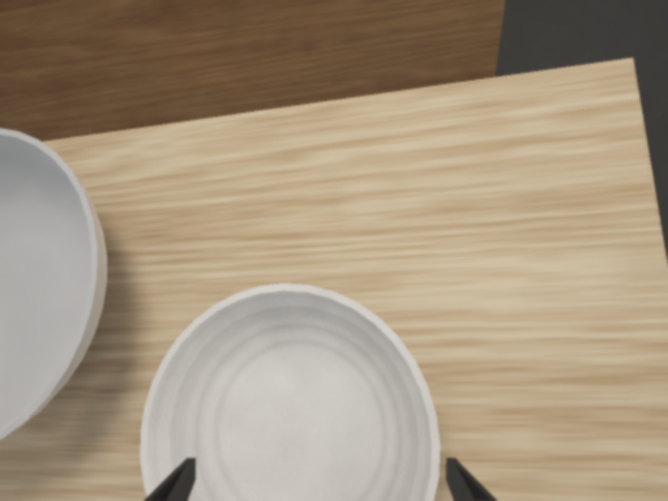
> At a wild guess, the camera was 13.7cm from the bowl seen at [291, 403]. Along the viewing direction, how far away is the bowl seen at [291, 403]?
23.6cm
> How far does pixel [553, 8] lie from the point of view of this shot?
90.1cm
